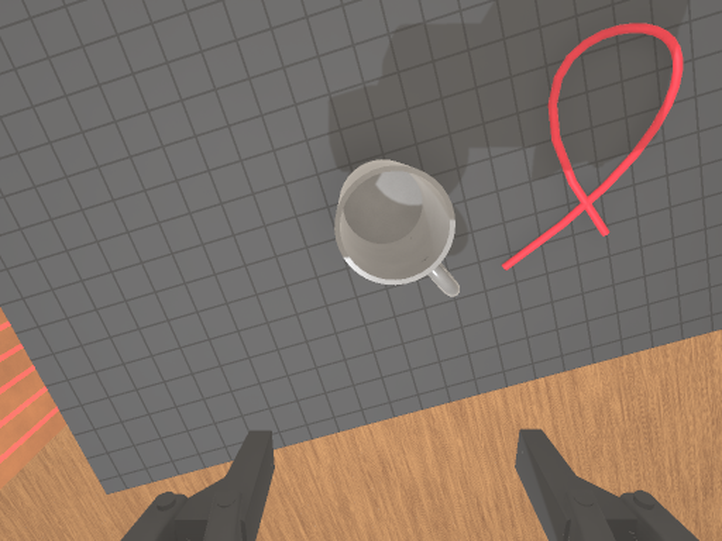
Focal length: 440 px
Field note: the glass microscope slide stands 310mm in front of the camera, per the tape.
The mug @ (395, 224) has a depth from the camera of 339mm.
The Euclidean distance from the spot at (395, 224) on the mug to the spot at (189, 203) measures 159mm.
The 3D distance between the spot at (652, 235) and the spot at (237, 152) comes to 333mm.
